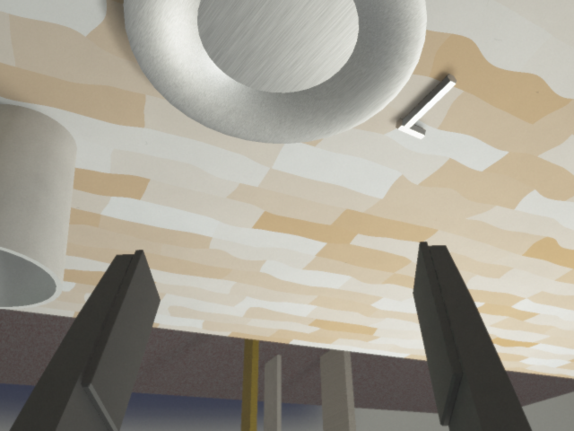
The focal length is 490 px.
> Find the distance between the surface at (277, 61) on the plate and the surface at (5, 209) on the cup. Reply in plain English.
The distance from the surface at (277, 61) on the plate to the surface at (5, 209) on the cup is 15.3 centimetres.
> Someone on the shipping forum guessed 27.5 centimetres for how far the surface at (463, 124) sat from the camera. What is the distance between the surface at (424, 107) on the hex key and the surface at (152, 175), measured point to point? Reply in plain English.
The 3D distance between the surface at (424, 107) on the hex key and the surface at (152, 175) comes to 18.7 centimetres.
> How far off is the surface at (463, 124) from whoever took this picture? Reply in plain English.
The surface at (463, 124) sits 30.2 centimetres from the camera.
